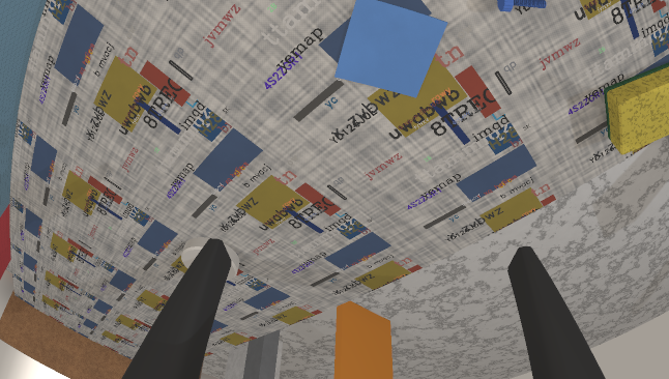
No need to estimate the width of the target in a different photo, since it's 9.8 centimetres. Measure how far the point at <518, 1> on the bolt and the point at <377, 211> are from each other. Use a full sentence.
Measured in 3D, the distance from the point at <518, 1> on the bolt to the point at <377, 211> is 28.4 centimetres.

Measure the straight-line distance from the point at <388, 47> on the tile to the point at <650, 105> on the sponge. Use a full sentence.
Going straight from the point at <388, 47> on the tile to the point at <650, 105> on the sponge covers 27.5 centimetres.

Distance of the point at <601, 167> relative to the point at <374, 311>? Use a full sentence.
Measured in 3D, the distance from the point at <374, 311> to the point at <601, 167> is 220.8 centimetres.

